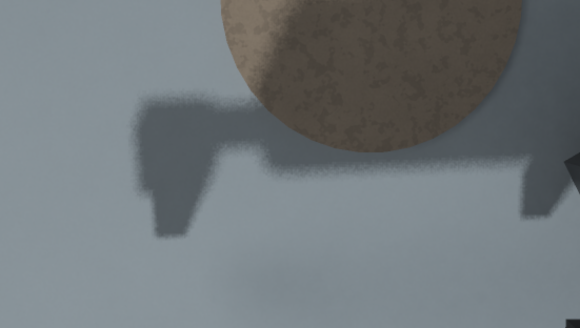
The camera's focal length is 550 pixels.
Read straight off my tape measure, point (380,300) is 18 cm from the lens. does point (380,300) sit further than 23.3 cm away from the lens no
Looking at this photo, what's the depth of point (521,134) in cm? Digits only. 17.2
